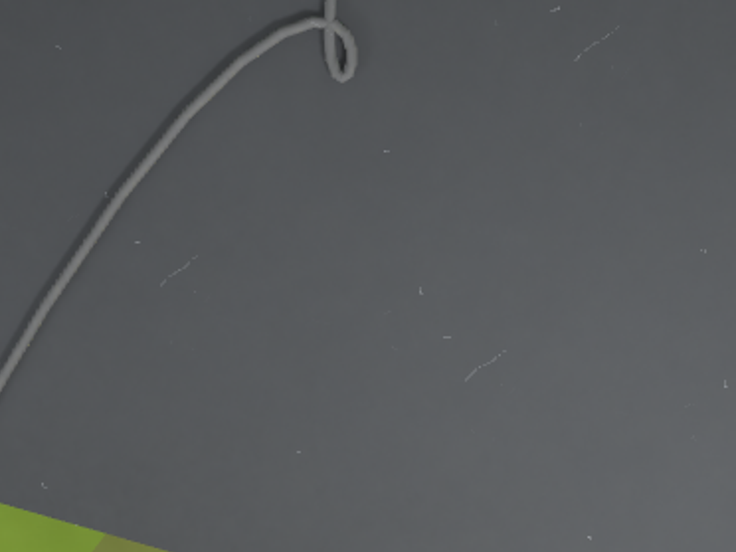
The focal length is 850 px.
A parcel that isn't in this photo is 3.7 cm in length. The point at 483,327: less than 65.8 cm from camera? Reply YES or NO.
YES
